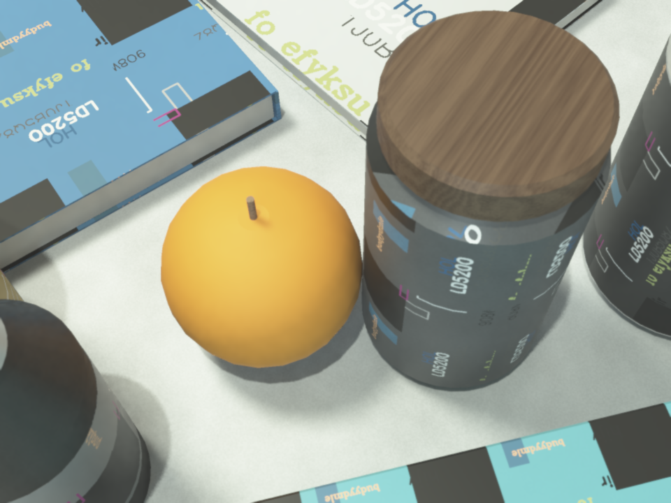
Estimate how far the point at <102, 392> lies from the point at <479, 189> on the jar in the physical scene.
Approximately 11.9 cm.

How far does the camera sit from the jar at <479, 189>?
Approximately 20 cm.

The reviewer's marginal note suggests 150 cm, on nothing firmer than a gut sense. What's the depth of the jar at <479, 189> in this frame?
Approximately 20 cm.

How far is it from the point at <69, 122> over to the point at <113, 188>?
Approximately 3.5 cm.

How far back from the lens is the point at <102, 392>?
Approximately 23.8 cm.

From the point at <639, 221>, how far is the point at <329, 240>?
Approximately 10.2 cm.

